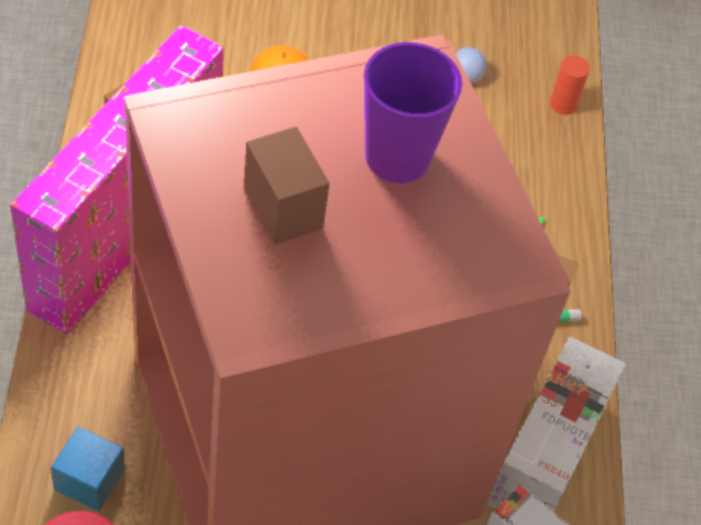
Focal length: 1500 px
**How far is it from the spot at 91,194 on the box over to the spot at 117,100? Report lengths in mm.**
116

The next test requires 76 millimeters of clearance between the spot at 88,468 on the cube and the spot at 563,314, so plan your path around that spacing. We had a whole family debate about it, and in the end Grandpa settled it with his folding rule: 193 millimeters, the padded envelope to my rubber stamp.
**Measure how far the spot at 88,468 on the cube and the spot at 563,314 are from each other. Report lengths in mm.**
532

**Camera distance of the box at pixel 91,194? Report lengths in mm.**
1429

